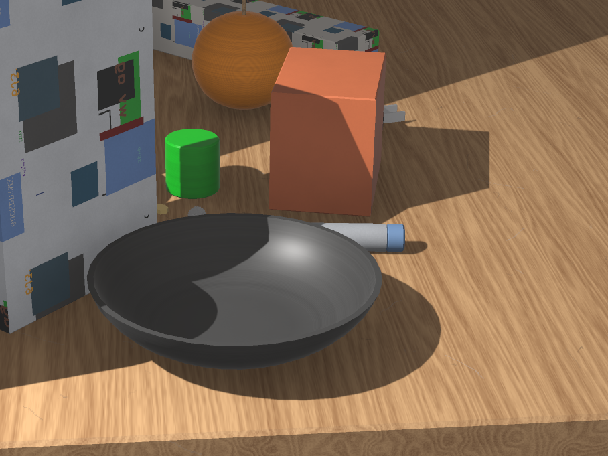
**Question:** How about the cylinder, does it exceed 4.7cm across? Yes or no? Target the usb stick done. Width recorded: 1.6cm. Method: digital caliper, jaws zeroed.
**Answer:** no

